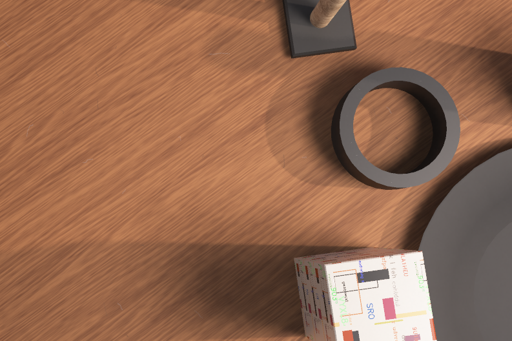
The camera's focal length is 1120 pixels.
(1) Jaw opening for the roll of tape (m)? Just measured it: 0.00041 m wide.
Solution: That 0.00041 m doesn't fit this picture. I'd estimate 0.104 m.
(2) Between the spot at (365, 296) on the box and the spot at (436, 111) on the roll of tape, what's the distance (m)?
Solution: Straight line: 0.231 m.
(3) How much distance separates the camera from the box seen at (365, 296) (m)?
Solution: It's about 0.758 m away.
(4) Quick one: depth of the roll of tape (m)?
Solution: It's about 0.933 m away.
